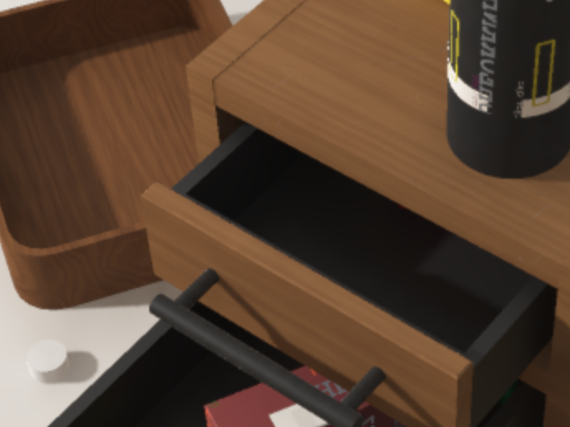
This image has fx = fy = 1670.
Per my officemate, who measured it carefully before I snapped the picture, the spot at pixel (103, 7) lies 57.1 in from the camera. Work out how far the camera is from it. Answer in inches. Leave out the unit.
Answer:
57.1
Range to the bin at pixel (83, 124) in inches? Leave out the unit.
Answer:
55.7
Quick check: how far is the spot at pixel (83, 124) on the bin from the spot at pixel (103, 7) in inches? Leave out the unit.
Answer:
4.3
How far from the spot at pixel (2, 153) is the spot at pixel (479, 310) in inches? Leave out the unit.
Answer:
26.5
